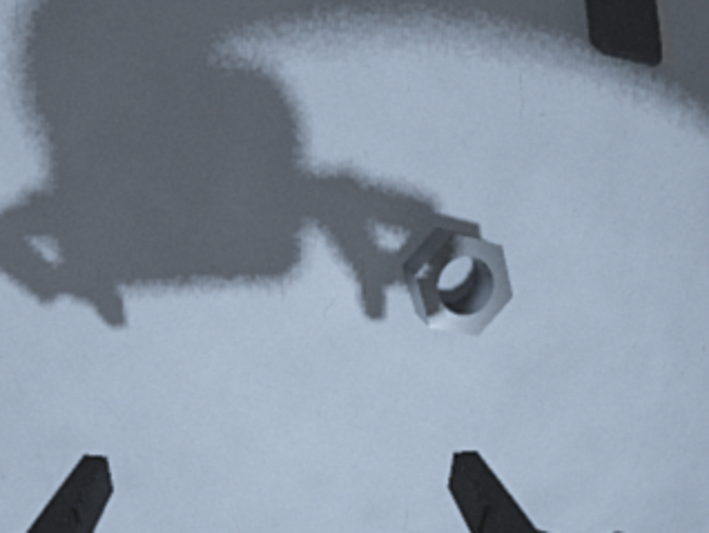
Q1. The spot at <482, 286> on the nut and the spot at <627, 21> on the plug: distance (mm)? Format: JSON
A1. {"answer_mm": 122}

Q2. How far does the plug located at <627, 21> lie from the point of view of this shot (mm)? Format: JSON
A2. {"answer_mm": 166}

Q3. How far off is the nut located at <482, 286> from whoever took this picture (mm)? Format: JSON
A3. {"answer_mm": 178}

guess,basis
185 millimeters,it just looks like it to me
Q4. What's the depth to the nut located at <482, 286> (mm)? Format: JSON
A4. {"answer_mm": 178}

